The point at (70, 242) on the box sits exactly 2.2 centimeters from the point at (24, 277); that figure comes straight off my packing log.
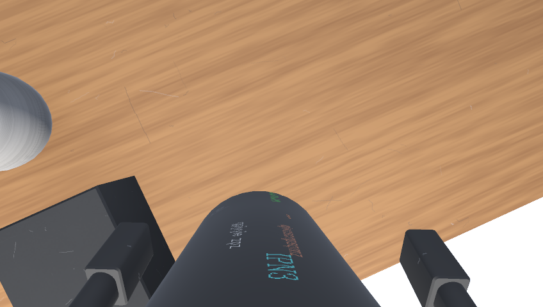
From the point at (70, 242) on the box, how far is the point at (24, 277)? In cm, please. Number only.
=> 2.2
